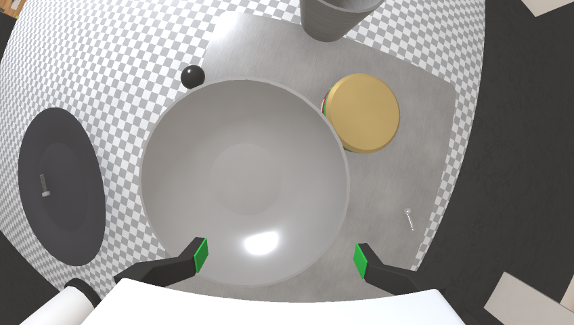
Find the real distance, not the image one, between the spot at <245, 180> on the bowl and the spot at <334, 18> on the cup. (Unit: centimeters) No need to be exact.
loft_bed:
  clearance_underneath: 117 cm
19 cm.

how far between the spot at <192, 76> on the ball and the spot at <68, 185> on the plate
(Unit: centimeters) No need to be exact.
26 cm.

